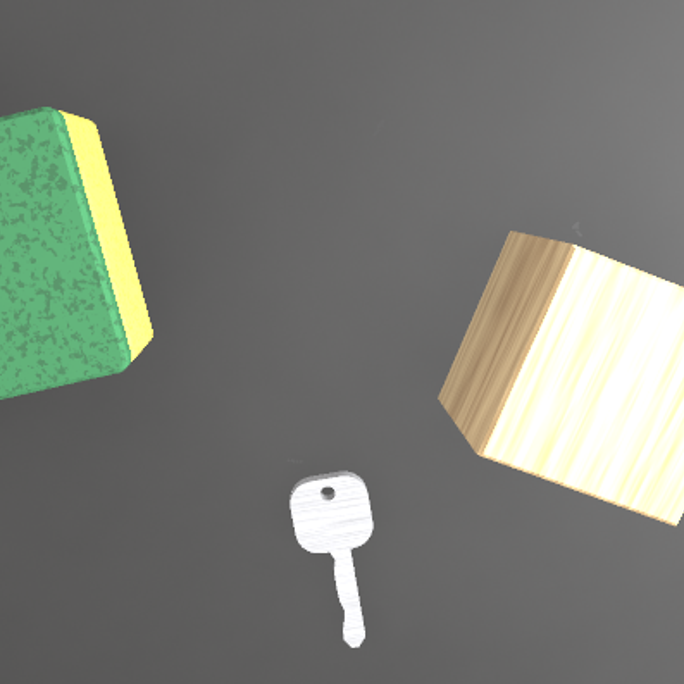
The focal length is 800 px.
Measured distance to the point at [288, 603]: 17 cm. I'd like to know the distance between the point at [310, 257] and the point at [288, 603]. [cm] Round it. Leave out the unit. 7
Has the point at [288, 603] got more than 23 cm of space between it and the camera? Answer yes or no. No
